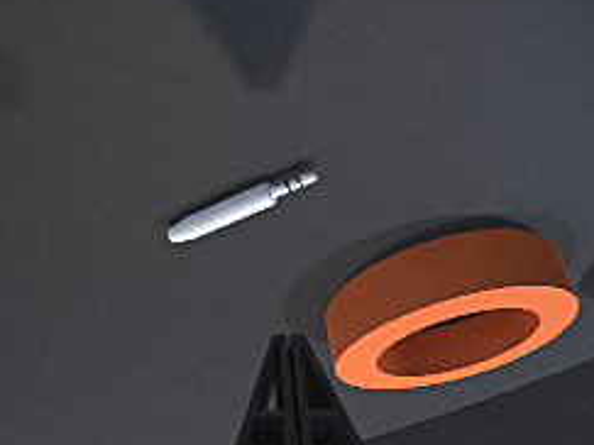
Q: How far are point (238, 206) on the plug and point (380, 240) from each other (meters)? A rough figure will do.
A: approx. 0.06 meters
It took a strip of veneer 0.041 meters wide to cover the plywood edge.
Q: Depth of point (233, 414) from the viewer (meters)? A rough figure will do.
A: approx. 0.36 meters
